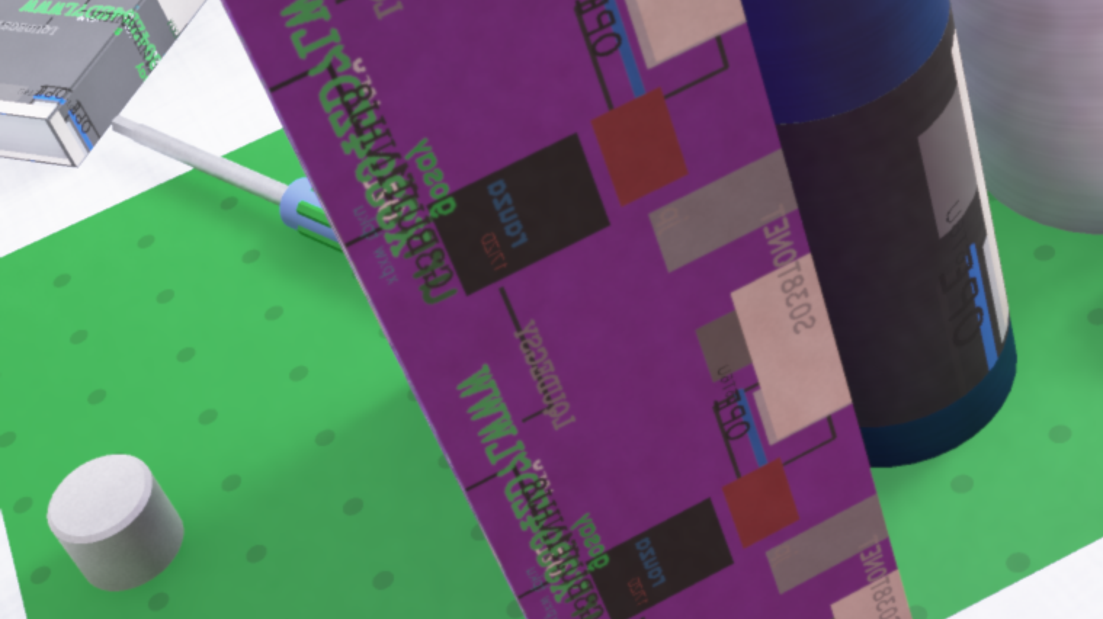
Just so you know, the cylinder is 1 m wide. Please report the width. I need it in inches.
It looks closer to 1 in, so I'd double-check that 1 m.

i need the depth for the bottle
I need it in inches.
~16.4 in

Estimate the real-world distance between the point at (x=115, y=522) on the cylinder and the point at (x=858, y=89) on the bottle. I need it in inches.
~8.4 in

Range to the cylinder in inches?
~20 in

